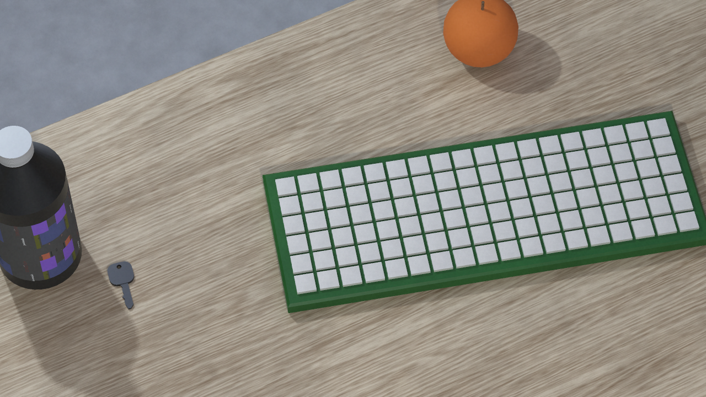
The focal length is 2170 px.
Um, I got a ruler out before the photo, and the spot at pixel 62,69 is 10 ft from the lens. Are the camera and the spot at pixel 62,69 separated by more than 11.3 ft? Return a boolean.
False
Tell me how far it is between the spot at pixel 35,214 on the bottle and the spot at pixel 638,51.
About 1.9 ft.
